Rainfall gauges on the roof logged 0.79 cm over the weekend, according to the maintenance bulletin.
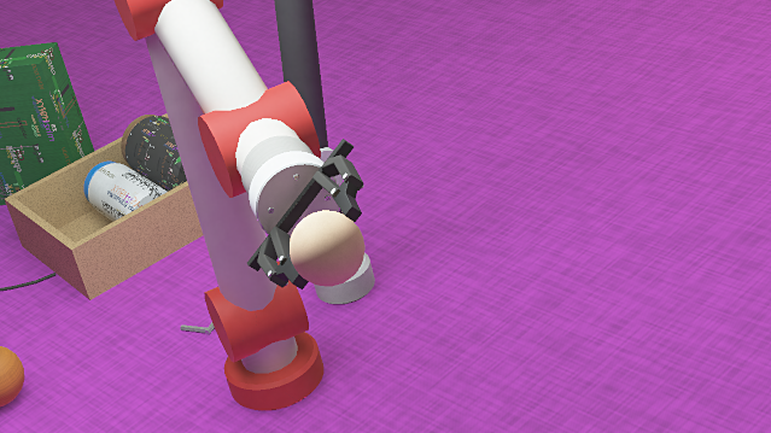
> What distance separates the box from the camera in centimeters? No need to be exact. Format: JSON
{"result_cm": 211}
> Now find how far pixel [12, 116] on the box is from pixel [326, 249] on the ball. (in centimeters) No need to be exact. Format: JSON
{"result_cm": 103}
